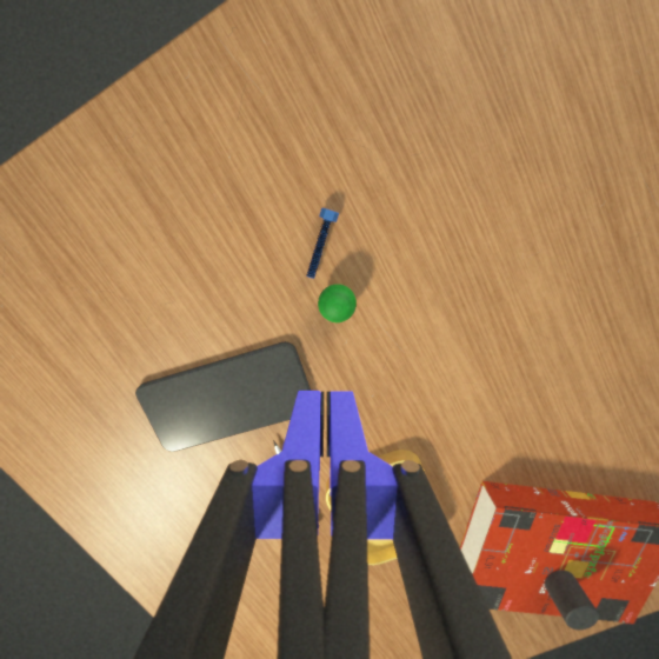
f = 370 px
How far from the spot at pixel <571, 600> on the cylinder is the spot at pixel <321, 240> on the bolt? 39.4 cm
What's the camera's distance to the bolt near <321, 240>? 29.4 cm
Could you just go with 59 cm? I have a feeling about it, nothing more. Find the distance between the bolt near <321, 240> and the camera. 29.4 cm
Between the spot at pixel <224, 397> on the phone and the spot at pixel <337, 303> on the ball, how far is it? 13.9 cm
